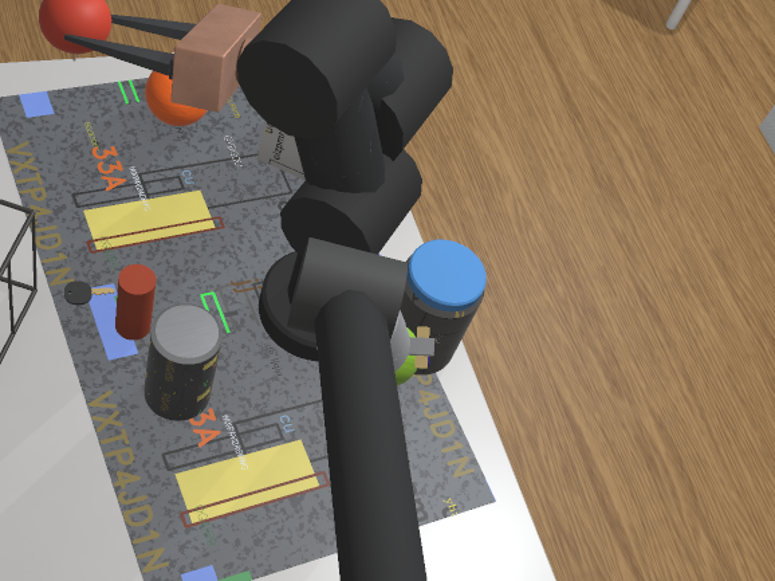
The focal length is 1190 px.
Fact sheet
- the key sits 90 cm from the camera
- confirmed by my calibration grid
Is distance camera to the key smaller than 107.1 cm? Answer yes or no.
yes
